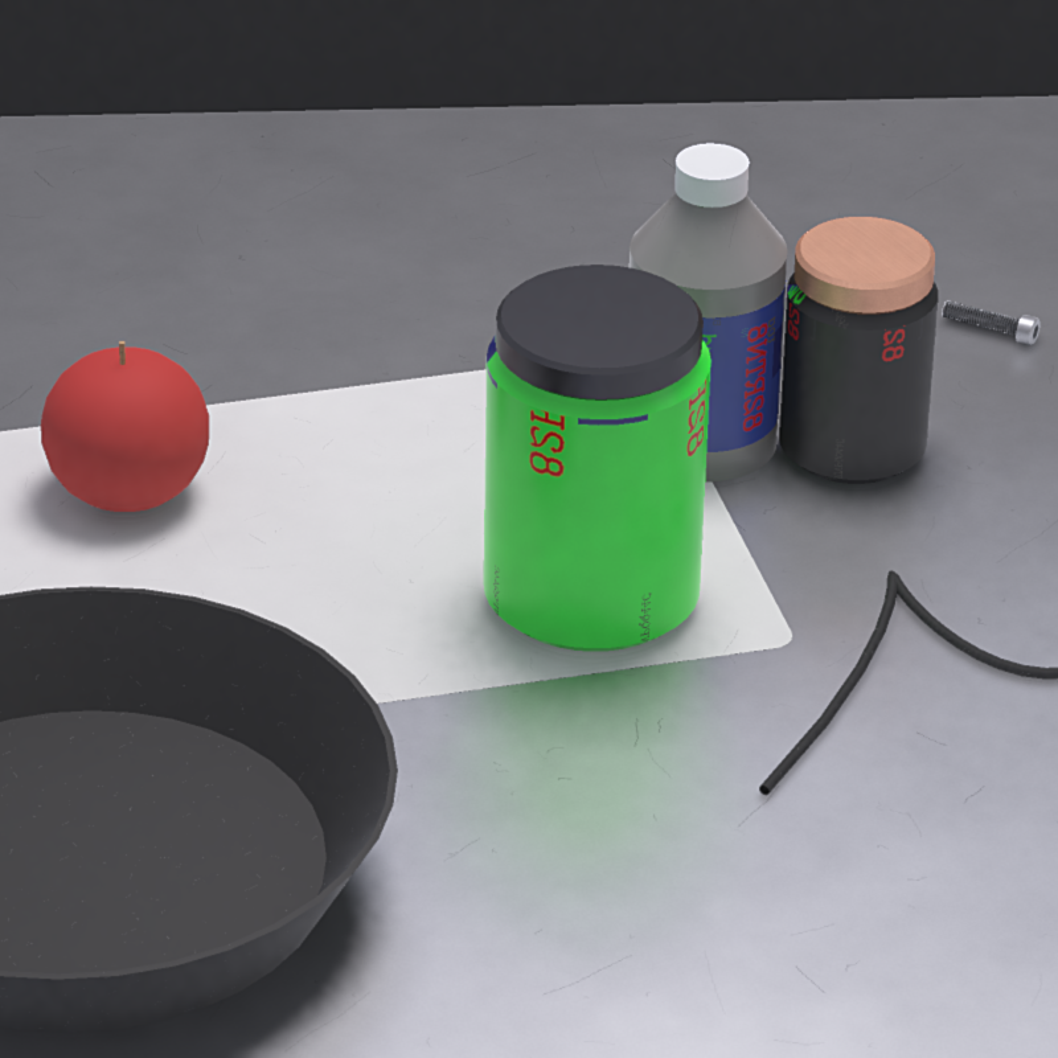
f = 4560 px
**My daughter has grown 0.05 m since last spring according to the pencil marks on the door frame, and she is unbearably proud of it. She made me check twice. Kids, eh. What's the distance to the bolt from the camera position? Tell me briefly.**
Approximately 2.02 m.

